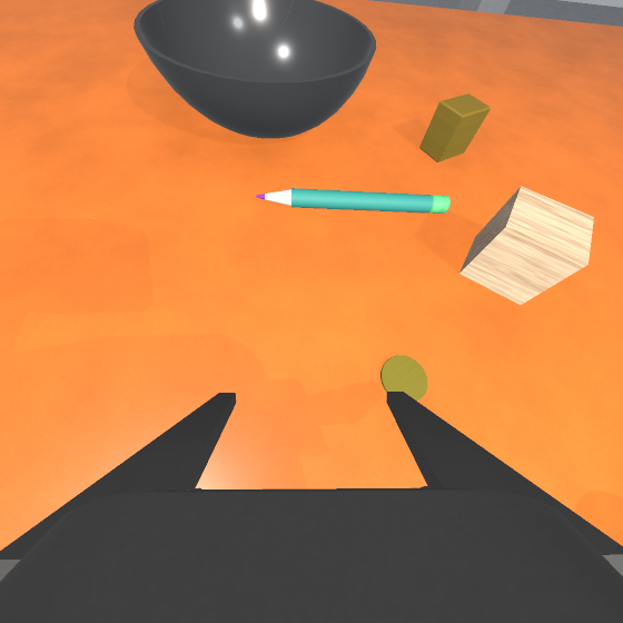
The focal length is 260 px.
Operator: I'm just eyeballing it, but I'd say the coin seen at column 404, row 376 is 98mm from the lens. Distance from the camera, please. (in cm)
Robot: 11.6 cm
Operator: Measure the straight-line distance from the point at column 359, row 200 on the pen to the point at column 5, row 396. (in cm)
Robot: 19.1 cm
